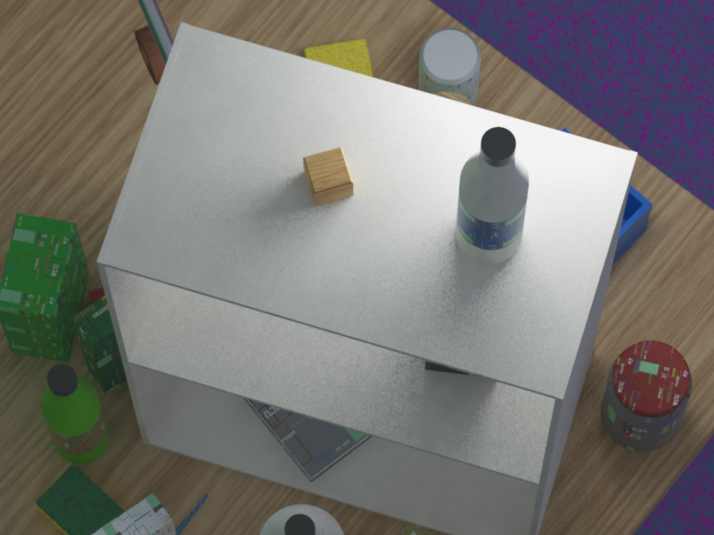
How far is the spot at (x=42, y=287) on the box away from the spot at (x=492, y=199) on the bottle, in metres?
0.77 meters

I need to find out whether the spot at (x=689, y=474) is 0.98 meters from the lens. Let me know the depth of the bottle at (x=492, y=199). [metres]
2.78 meters

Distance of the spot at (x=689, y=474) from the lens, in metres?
4.27 meters

